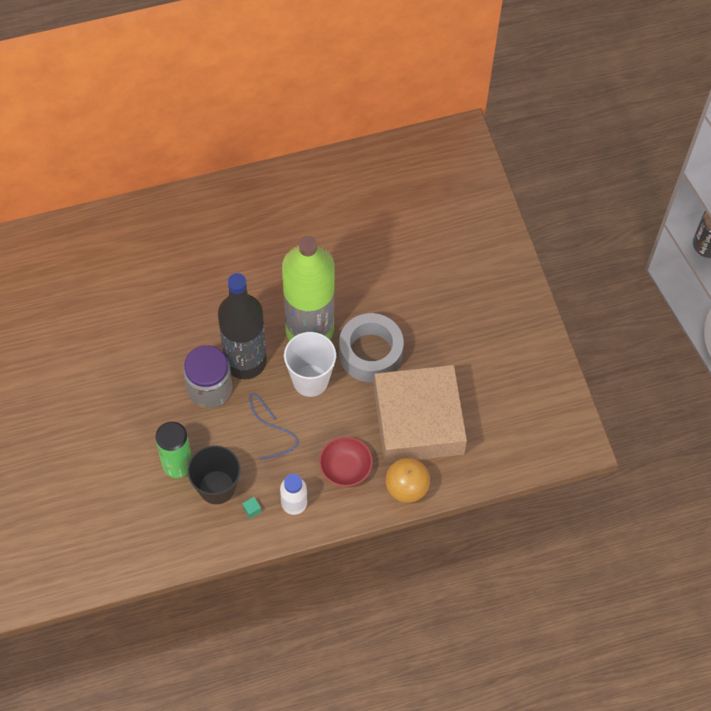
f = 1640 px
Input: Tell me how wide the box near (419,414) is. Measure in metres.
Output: 0.14 m.
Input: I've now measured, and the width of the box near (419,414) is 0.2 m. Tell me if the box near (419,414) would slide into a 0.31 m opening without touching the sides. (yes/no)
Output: Yes.
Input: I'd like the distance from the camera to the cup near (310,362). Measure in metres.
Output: 4.06 m.
